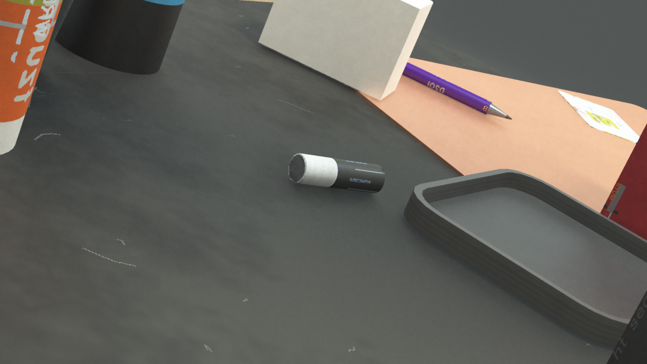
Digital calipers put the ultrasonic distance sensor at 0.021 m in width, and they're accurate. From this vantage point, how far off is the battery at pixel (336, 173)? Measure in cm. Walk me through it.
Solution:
Physical size ≈ 1.4 cm
Endpoints: (334, 187), (338, 159)
Apparent size = √((338 − 334)² + (187 − 159)²) = 28 px
Focal length ≈ 1200 px
Depth = focal length × physical size / apparent size = 1200 × 1.4 / 28 = 60.0 cm
